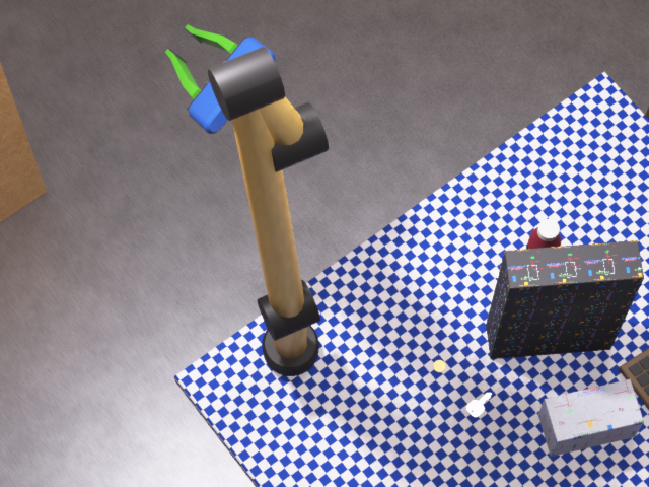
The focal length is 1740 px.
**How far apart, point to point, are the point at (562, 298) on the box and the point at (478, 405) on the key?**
0.27 metres

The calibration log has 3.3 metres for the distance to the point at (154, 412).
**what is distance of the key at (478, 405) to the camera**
2.59 metres

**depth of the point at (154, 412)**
3.3 metres

